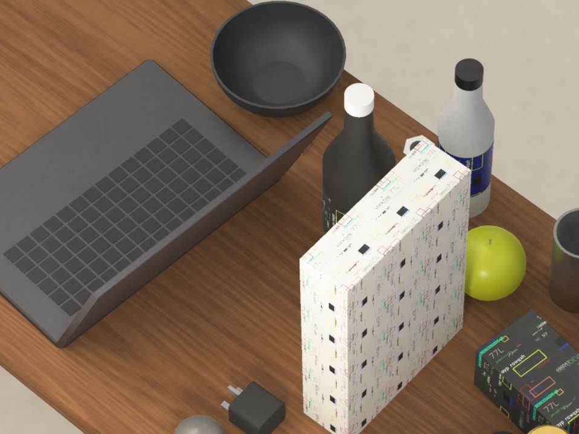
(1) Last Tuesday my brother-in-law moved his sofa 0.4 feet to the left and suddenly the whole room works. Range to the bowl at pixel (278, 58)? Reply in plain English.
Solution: In camera coordinates, the bowl at pixel (278, 58) has a depth of 11.2 feet.
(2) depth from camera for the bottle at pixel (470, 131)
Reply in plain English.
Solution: The bottle at pixel (470, 131) sits 10.4 feet from the camera.
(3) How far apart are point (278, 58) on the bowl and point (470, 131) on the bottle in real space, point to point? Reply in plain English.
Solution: The segment joining point (278, 58) on the bowl and point (470, 131) on the bottle has a length of 1.1 feet.
